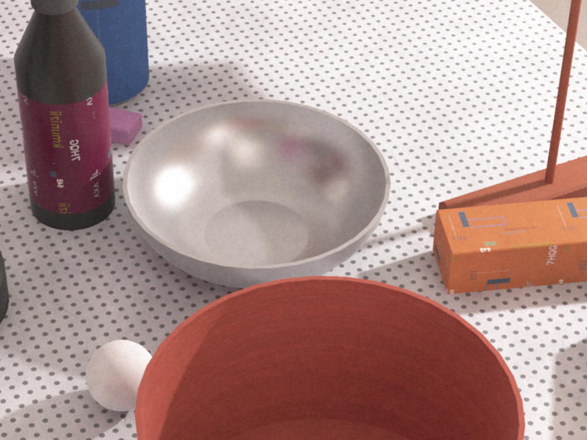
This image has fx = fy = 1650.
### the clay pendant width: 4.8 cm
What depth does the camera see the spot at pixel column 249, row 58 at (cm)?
128.2 centimeters.

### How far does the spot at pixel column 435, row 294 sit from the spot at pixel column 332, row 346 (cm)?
14.8 centimeters.

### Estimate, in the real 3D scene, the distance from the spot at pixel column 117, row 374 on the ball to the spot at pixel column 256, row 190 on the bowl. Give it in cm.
22.7 centimeters.

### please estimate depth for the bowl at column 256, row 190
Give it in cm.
115.2 centimeters.

